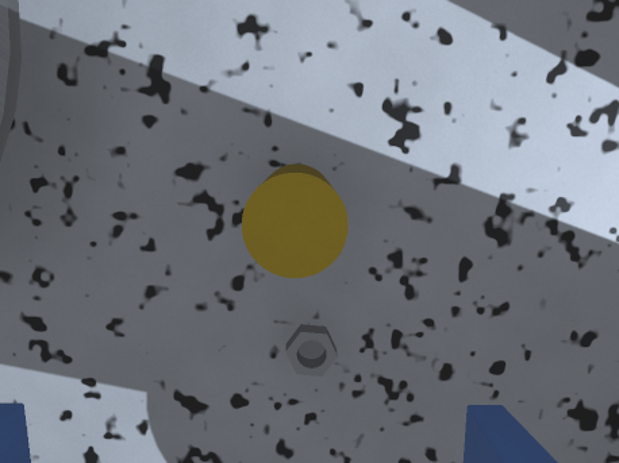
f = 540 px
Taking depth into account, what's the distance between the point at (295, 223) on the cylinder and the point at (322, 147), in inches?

2.5 in

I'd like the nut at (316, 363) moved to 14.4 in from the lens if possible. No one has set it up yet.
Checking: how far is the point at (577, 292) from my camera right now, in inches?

7.6 in

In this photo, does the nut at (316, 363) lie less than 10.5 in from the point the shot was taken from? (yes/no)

yes

